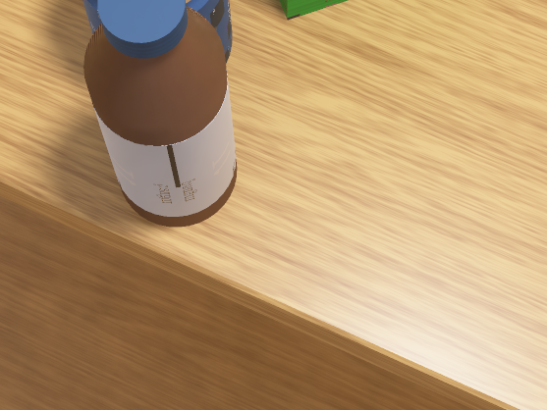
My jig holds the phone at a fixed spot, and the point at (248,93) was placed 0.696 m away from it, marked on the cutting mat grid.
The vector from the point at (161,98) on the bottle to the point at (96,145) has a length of 0.143 m.
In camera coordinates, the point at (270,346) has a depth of 1.5 m.
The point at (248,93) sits 0.696 m from the camera.
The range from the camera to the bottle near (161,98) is 0.552 m.
